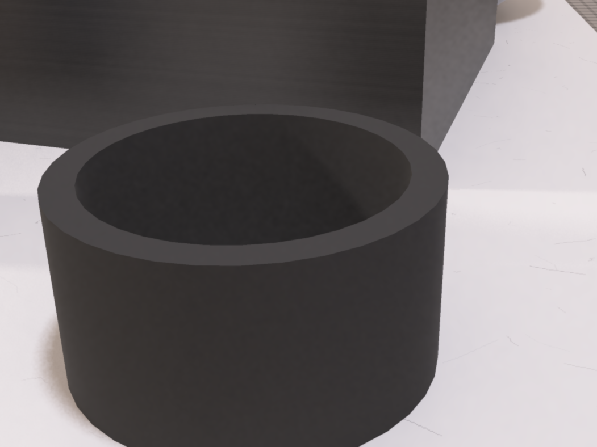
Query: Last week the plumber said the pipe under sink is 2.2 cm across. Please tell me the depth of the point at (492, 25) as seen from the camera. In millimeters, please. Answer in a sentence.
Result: It's roughly 459 mm from the lens.
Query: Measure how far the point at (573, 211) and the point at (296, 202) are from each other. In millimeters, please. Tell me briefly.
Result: ~100 mm
